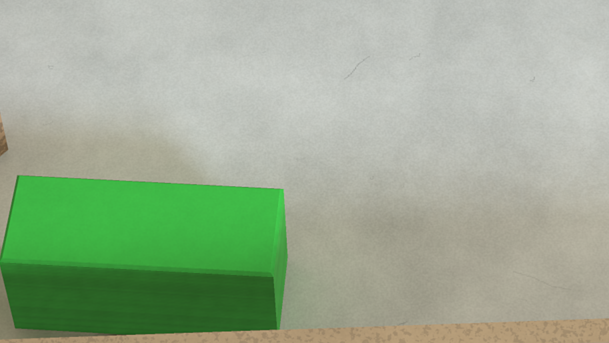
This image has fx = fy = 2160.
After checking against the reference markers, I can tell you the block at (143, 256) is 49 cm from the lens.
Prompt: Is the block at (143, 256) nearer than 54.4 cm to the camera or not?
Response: yes

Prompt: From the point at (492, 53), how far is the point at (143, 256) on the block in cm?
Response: 12.2 cm

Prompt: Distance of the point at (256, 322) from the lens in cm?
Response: 50.2 cm

